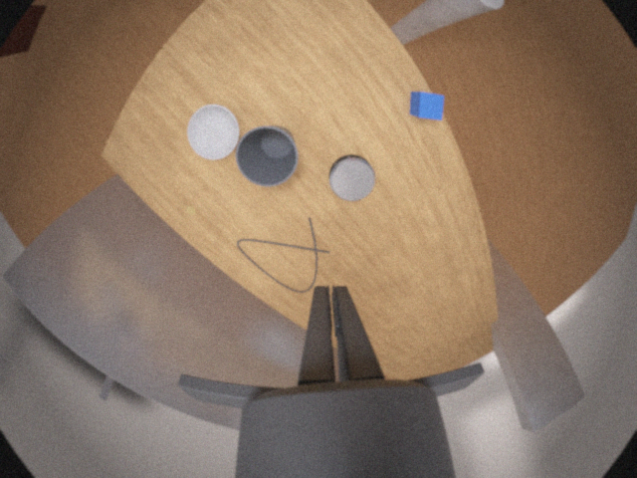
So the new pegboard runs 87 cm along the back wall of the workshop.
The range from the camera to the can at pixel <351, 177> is 40 cm.
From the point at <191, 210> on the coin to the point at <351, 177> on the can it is 36 cm.
